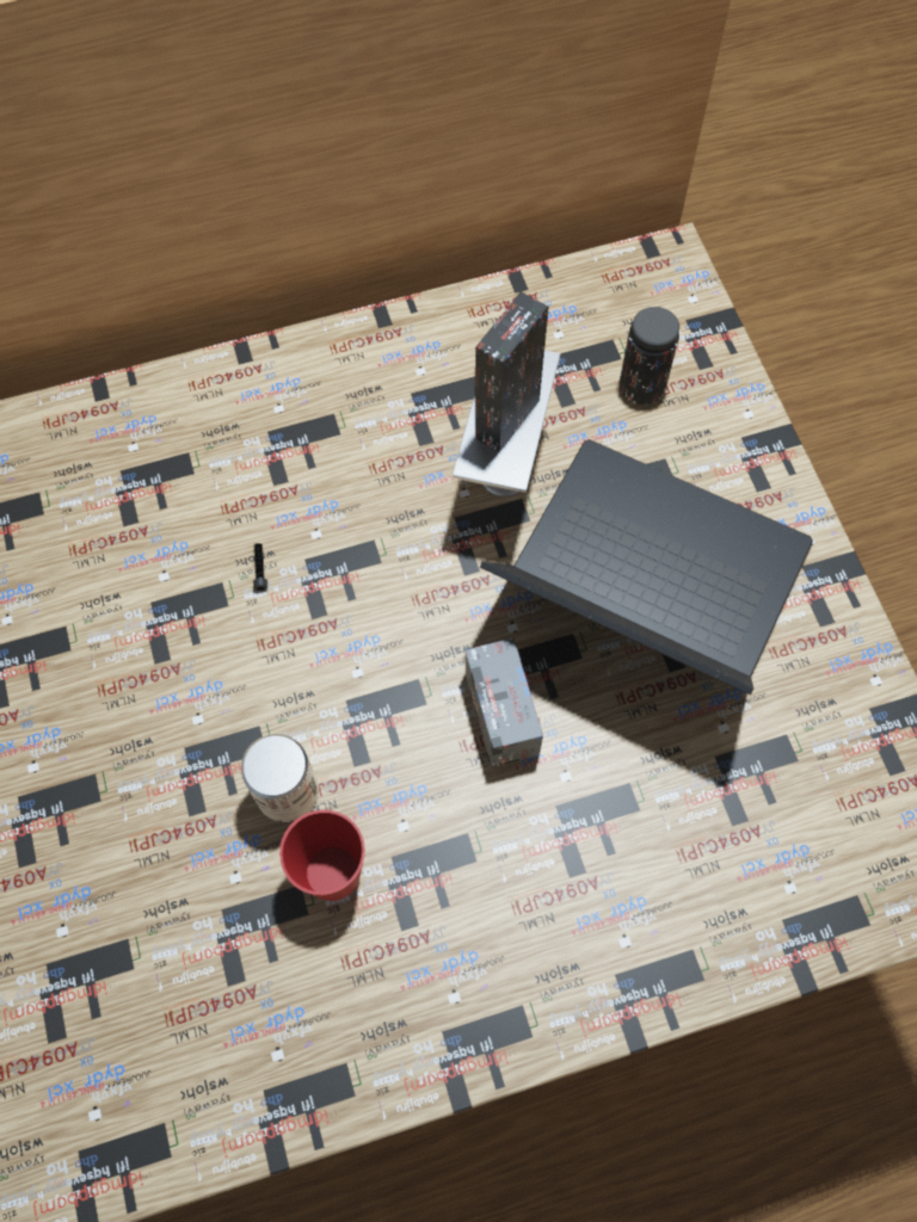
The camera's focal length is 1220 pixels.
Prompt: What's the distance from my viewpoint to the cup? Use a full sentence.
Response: The depth of the cup is 1.4 m.

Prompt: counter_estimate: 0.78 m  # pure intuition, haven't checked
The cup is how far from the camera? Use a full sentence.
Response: The camera sees the cup at a depth of 1.4 m.

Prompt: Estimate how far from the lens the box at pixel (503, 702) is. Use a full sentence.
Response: The box at pixel (503, 702) is at a depth of 1.39 m.

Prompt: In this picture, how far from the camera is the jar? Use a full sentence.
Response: The range from the camera to the jar is 1.53 m.

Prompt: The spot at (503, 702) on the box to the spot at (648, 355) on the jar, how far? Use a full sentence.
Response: In the real scene, the spot at (503, 702) on the box and the spot at (648, 355) on the jar are separated by 0.49 m, point to point.

